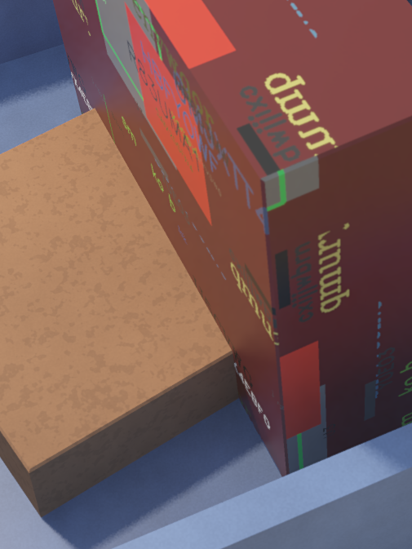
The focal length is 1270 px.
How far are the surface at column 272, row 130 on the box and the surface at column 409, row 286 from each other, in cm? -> 8.3 cm.
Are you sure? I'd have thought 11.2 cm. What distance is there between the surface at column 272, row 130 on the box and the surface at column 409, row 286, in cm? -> 8.3 cm.
